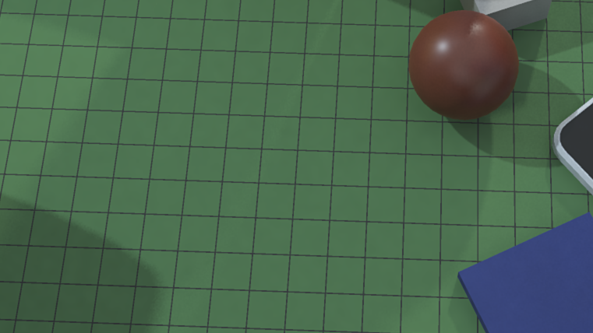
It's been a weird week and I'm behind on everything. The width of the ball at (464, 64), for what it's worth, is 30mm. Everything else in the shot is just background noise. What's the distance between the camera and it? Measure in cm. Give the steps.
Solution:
True span = 3.0 cm (as stated)
Opposite edges: (424, 26), (502, 103)
Span in pixels = sqrt((502 - 424)^2 + (103 - 26)^2) = 110 px
Focal length ≈ 1140 px
Depth = focal length * true span / span in pixels = 1140 * 3.0 / 110 = 31.1 cm
